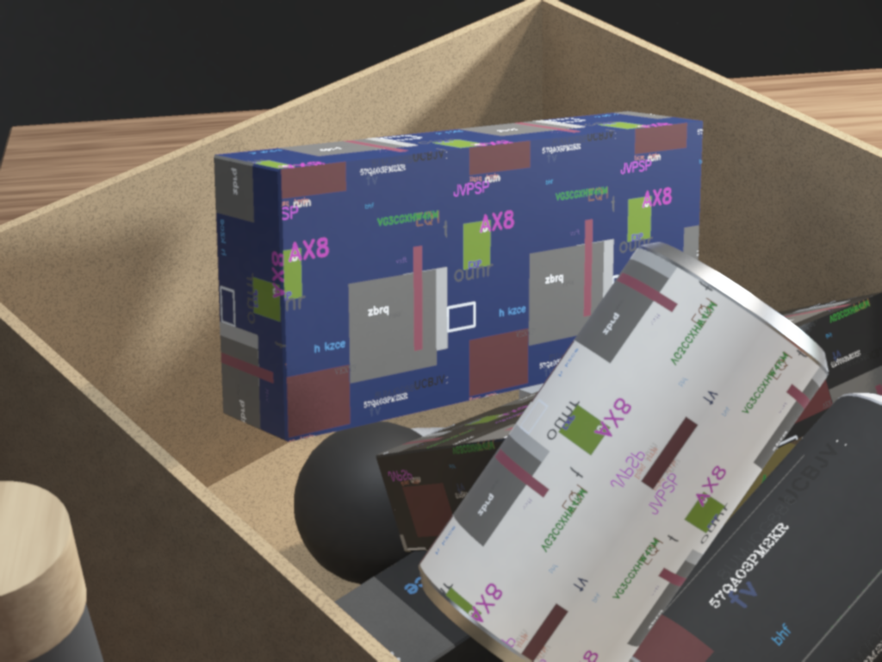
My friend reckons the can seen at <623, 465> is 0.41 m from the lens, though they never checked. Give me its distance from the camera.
0.456 m
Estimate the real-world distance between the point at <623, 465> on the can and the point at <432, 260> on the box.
0.115 m
